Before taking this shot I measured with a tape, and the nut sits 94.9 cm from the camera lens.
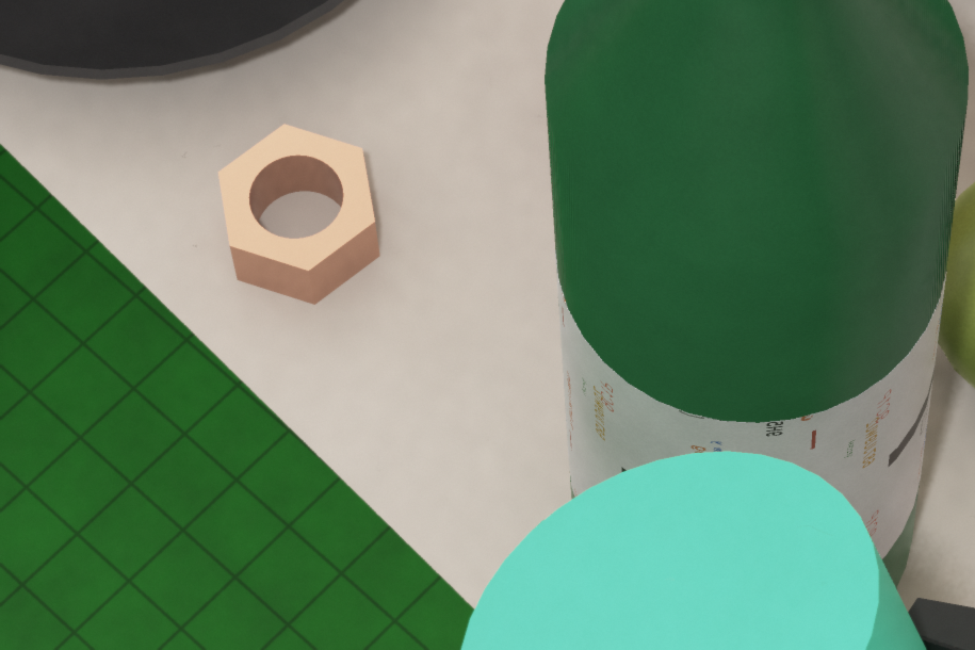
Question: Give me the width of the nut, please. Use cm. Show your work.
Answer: Depth ≈ 94.9 cm (from the question)
Endpoints: (227, 226), (371, 202)
Apparent span = sqrt((371 - 227)^2 + (226 - 202)^2) = 146 px
Focal length ≈ 4050 px
Actual span = depth * apparent span / focal length = 94.9 * 146 / 4050 = 3.4 cm
